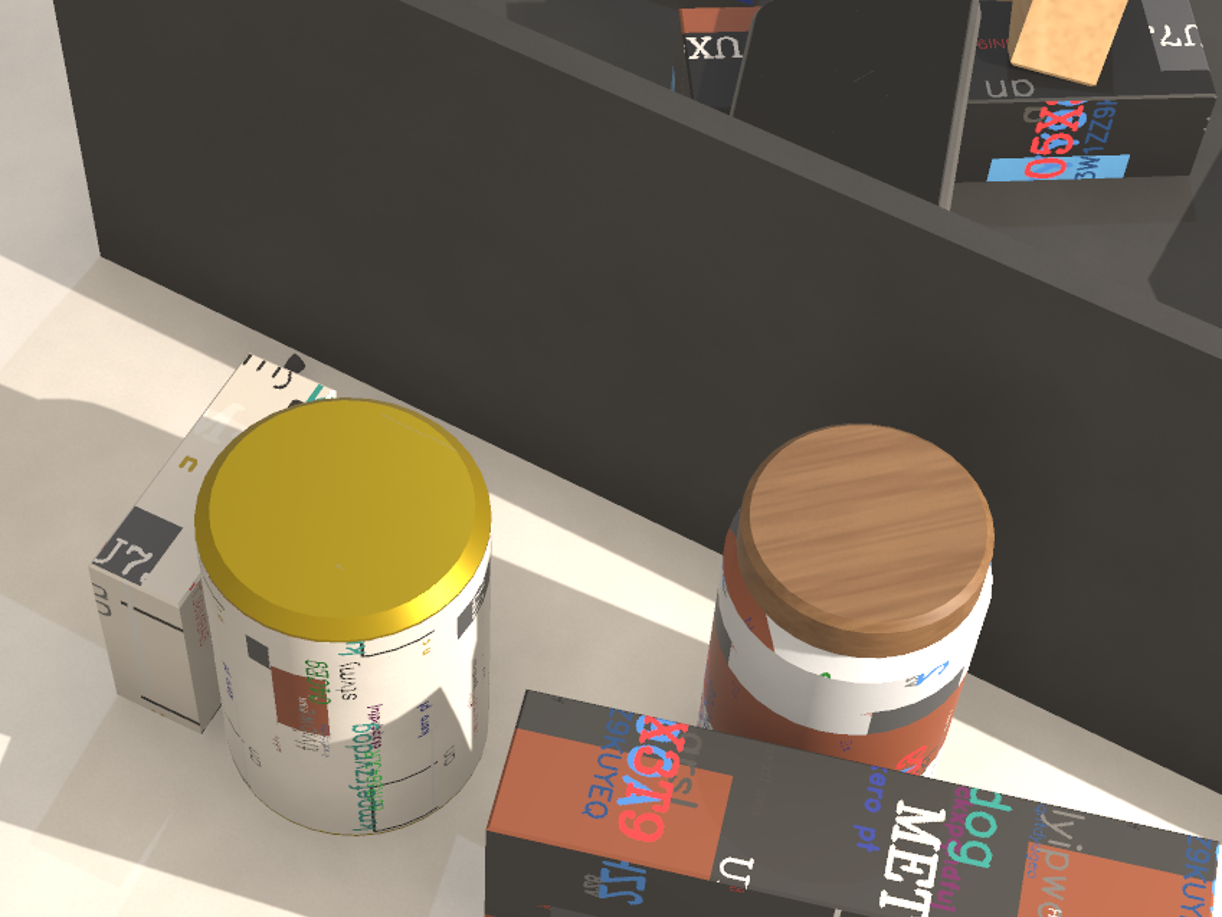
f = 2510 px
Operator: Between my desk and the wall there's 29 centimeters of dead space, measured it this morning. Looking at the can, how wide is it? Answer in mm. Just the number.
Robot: 71
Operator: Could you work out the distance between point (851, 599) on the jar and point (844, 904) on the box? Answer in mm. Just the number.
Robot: 74
